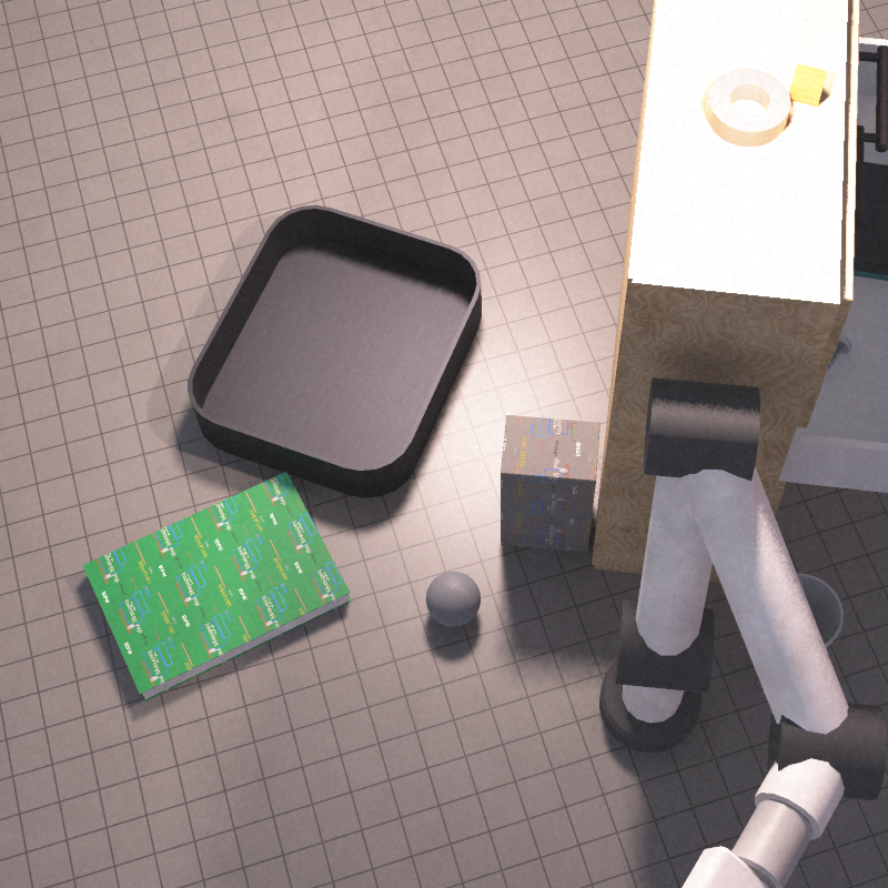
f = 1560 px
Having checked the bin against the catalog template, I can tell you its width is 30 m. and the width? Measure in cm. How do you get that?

30 m can't be right, so I'll go by the picture.
Distance from the camera ≈ 173.2 cm
Opposite edges: (230, 299), (446, 398)
Apparent size = √((446 - 230)² + (398 - 299)²) = 238 px
Physical size = distance from the camera · apparent size / focal length = 173.2 · 238 / 1560 = 26.4 cm
